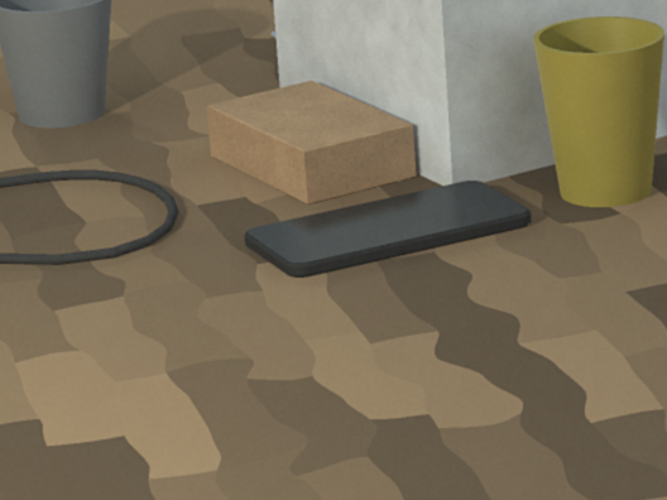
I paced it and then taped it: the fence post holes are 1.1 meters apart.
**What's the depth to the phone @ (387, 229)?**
about 1.87 meters

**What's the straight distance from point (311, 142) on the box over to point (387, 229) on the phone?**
about 0.1 meters

